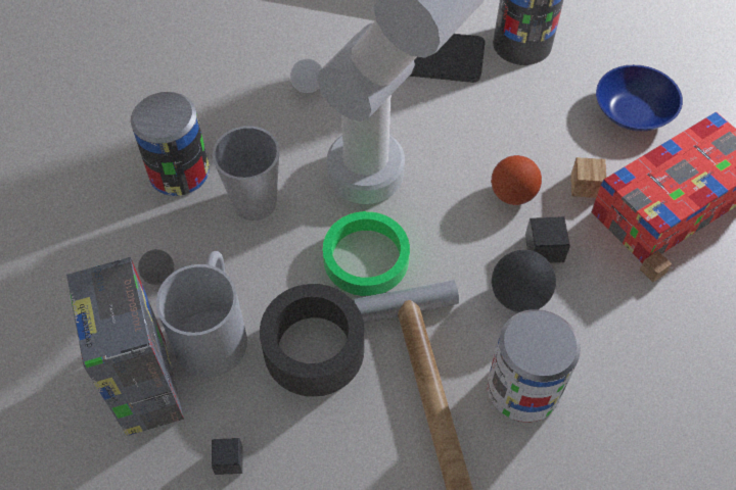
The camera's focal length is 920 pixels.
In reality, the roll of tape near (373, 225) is 9 cm wide.
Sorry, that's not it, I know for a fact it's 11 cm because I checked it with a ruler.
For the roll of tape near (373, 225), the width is 11 cm.
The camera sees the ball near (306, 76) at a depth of 133 cm.
